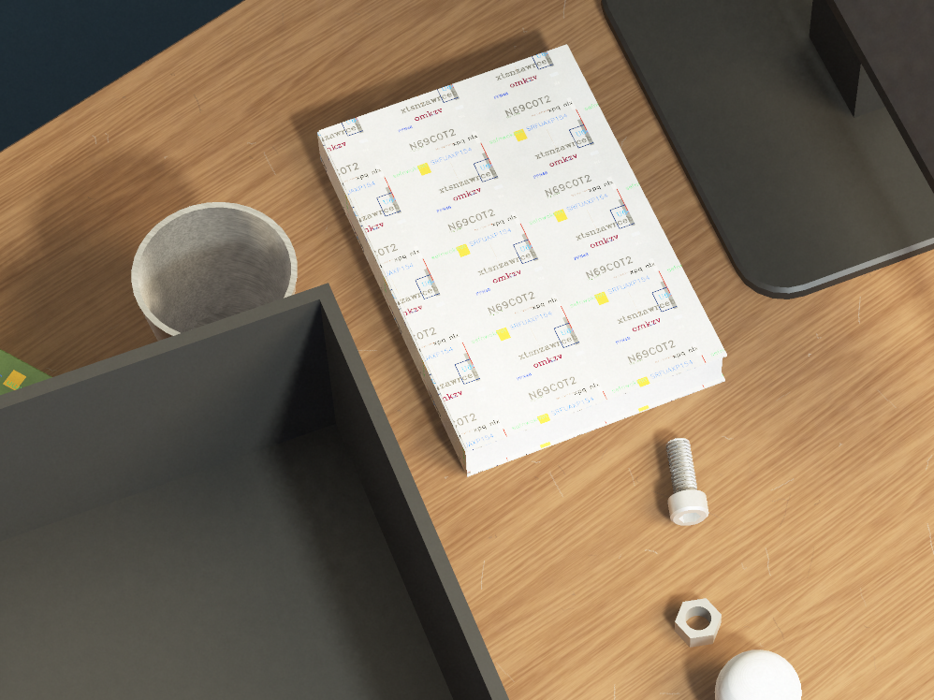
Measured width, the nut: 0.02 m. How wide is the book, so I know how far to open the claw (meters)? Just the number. 0.13
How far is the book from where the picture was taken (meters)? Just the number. 1.52
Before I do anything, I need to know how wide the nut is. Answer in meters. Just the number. 0.02
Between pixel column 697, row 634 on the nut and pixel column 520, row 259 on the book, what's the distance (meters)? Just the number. 0.2
